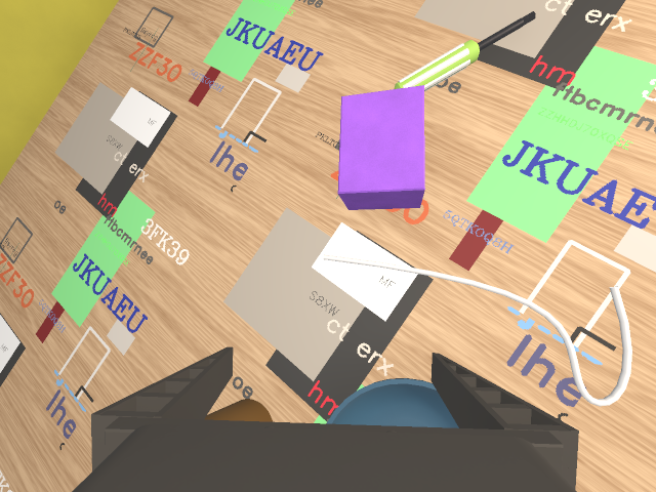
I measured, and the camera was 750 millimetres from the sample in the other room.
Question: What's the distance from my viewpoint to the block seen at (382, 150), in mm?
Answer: 197 millimetres

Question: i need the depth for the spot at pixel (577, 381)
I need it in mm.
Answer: 184 millimetres

